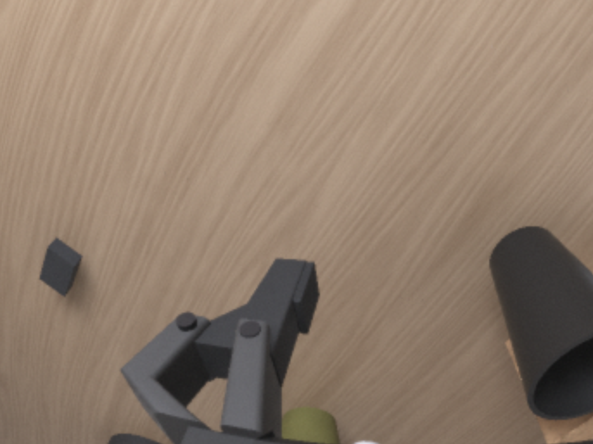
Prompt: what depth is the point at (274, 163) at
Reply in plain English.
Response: Along the camera's viewing axis, the point at (274, 163) is 24.9 centimetres out.

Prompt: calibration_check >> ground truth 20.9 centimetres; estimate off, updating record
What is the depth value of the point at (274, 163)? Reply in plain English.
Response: The depth at the point at (274, 163) is 20.9 centimetres.

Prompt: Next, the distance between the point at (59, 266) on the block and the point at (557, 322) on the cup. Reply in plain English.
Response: As the crow flies, the point at (59, 266) on the block to the point at (557, 322) on the cup is 25.7 centimetres.

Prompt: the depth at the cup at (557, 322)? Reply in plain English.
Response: Measured from the camera, the cup at (557, 322) is 14.9 centimetres away.

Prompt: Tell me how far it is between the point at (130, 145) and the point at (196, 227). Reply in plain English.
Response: Measured point to point, the point at (130, 145) and the point at (196, 227) are 5.3 centimetres apart.

